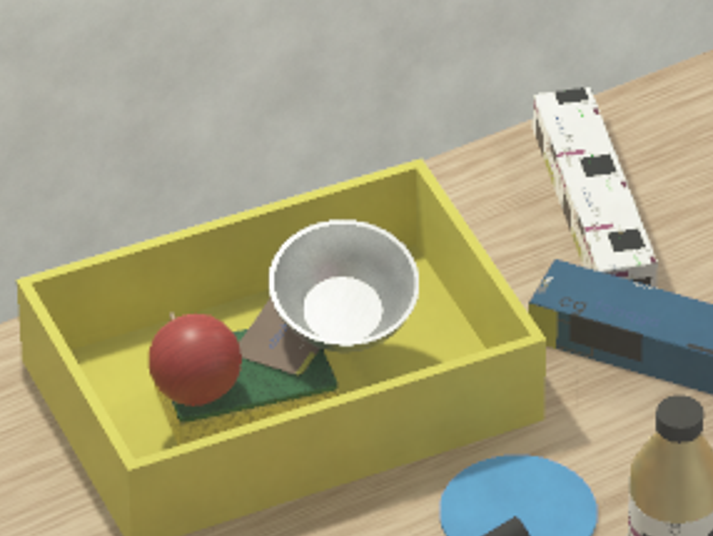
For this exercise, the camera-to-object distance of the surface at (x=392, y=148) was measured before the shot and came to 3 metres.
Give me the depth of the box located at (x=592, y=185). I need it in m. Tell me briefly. The depth is 2.63 metres.
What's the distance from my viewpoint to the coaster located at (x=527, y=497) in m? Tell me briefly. That's 2.5 metres.
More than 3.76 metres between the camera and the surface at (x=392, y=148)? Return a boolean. False
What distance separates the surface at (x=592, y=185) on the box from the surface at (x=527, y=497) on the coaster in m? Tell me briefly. Straight line: 0.2 metres.
